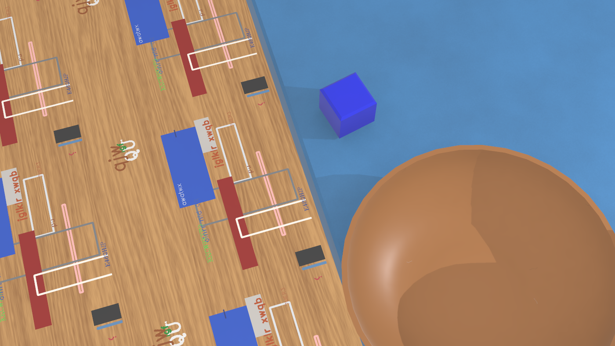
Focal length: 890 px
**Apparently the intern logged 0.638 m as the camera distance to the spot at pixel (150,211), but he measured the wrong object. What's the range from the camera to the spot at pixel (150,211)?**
1.261 m

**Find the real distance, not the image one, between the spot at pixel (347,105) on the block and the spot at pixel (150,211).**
0.772 m

